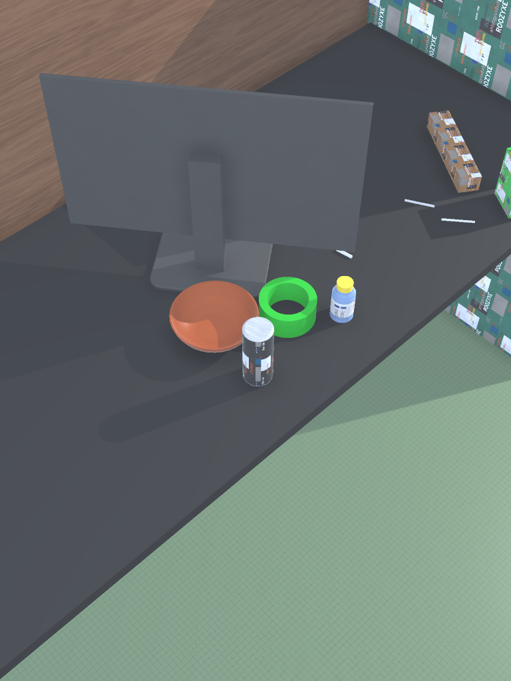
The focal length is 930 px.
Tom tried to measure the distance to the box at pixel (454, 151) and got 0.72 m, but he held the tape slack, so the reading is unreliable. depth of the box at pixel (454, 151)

Approximately 1.95 m

